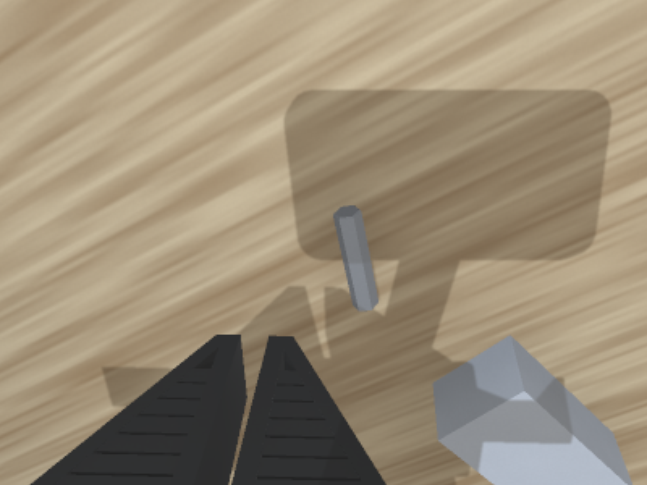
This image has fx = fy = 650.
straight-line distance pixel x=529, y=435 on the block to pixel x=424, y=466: 5.7 centimeters
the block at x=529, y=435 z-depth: 18.7 centimeters
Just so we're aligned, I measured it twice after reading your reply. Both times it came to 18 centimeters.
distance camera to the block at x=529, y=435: 18 centimeters
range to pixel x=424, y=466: 22.4 centimeters
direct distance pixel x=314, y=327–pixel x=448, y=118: 7.5 centimeters
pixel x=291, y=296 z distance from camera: 18.7 centimeters
